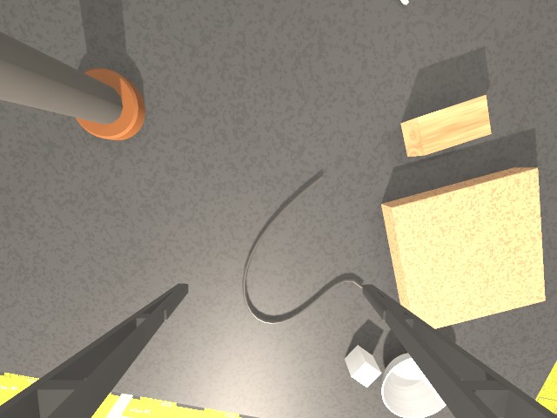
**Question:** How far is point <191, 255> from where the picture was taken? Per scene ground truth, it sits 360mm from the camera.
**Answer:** 360mm

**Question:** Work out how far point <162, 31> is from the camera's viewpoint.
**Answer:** 301mm

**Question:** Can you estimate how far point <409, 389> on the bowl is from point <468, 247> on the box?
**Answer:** 290mm

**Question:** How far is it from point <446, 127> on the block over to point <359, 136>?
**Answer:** 110mm

